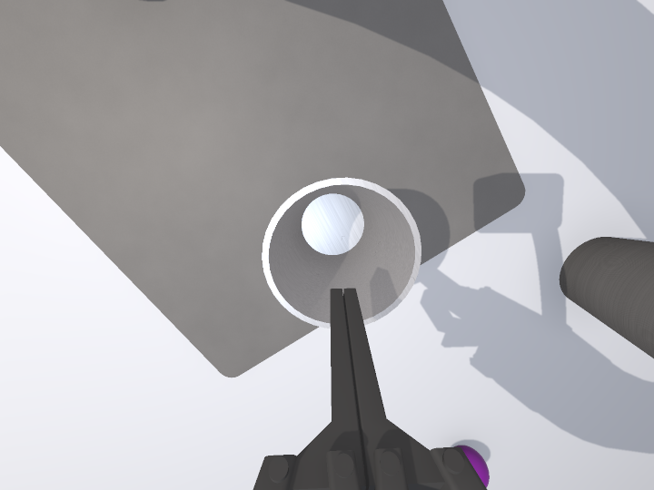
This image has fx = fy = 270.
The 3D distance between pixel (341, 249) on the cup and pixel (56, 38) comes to 226 millimeters.
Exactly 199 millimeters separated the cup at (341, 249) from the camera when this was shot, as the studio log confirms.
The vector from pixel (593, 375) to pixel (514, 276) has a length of 136 millimeters.
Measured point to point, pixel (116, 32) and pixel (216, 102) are 66 millimeters apart.
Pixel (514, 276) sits 217 millimeters from the camera.
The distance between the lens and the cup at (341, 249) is 199 millimeters.
